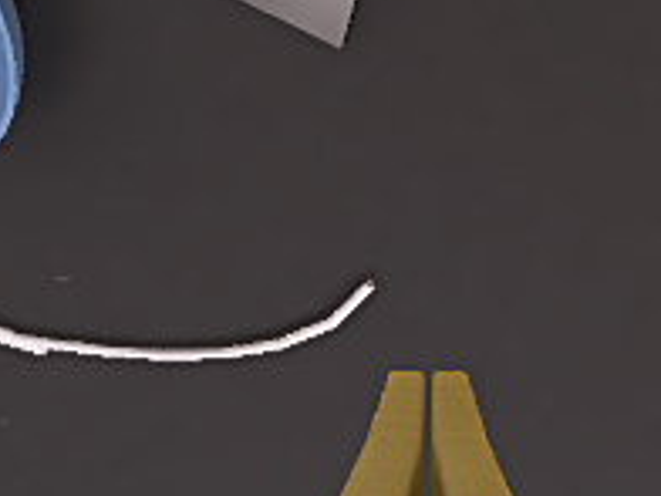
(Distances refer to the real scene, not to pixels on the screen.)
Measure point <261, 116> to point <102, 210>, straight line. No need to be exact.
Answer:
10 cm
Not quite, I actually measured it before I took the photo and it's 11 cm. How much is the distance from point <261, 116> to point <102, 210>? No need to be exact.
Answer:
11 cm
